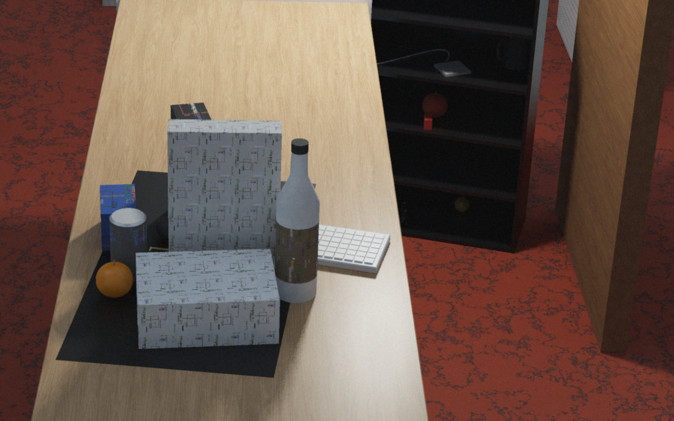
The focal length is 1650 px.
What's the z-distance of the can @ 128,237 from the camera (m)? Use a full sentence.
The range from the camera to the can @ 128,237 is 2.93 m.

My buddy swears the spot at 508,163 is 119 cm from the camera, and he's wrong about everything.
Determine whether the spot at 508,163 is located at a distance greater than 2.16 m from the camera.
Yep

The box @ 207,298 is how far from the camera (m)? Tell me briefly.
The box @ 207,298 sits 2.78 m from the camera.

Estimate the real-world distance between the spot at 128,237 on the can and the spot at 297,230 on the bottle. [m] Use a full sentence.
Measured in 3D, the distance from the spot at 128,237 on the can to the spot at 297,230 on the bottle is 0.31 m.

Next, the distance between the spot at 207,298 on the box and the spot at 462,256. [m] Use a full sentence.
From the spot at 207,298 on the box to the spot at 462,256 it is 1.95 m.

